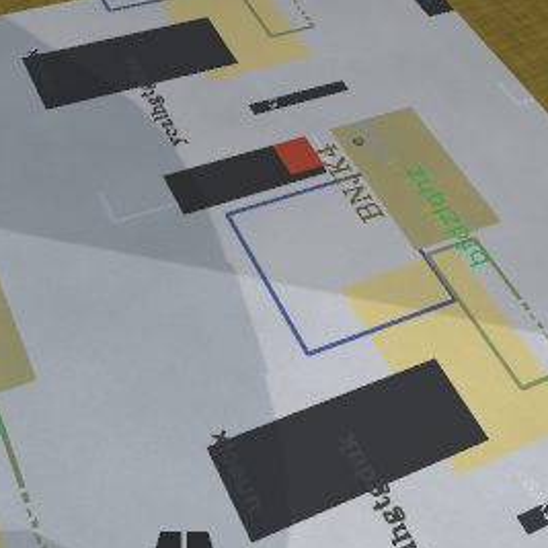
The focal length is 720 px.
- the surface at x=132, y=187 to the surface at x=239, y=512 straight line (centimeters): 7.9
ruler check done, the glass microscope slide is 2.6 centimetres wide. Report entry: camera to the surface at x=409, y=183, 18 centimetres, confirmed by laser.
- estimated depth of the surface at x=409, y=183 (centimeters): 18
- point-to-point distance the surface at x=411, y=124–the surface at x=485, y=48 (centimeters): 4
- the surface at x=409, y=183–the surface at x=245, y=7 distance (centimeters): 7.1
